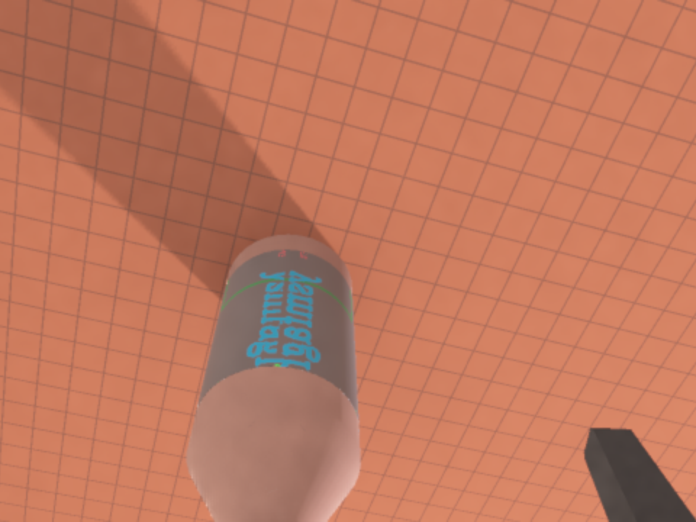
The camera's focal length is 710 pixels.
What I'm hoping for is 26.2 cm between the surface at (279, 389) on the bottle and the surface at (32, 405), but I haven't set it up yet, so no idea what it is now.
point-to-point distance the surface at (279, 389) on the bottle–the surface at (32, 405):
21.7 cm
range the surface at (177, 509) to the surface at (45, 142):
24.6 cm
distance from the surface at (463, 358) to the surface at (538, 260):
7 cm
